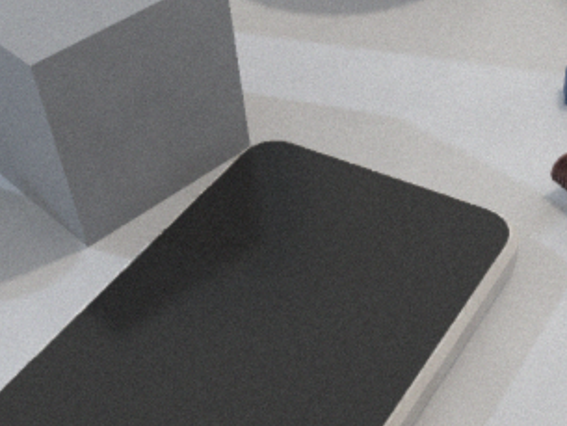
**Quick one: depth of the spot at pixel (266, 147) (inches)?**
9.2 in

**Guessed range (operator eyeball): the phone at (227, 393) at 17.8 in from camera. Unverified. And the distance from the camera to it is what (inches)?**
7.2 in

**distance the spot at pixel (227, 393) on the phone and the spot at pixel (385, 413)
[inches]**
1.2 in

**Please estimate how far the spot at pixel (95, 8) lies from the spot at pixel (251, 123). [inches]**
2.4 in

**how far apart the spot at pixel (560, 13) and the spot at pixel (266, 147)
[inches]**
4.1 in

